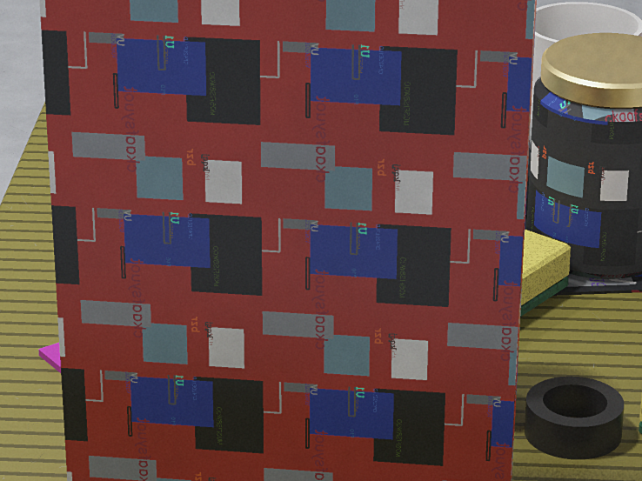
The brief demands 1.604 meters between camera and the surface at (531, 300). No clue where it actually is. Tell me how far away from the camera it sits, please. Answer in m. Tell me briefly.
1.206 meters.
